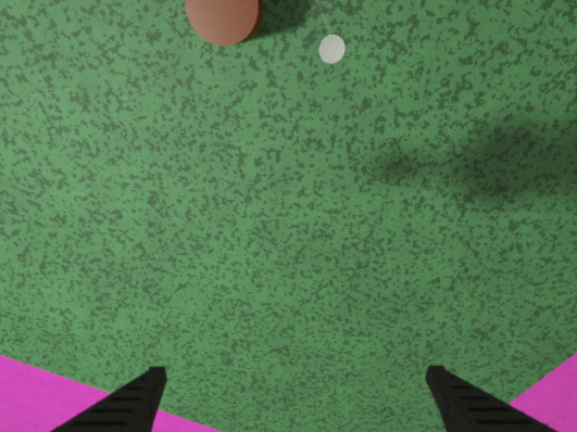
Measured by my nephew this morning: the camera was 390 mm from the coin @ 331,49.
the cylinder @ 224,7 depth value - 295 mm
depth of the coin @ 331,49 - 390 mm
